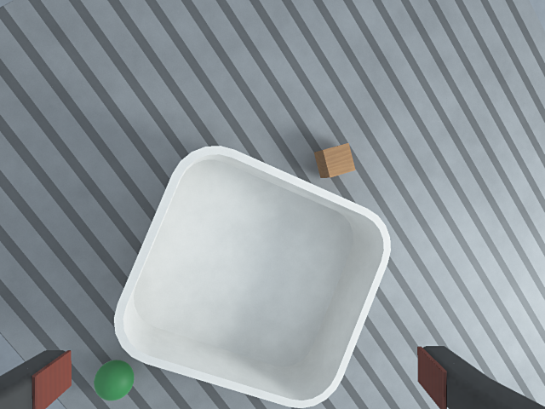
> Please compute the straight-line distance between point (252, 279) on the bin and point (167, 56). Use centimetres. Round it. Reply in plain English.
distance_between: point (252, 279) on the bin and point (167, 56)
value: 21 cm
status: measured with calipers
It comes to 21 cm.
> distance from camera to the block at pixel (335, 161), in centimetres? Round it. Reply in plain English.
35 cm.
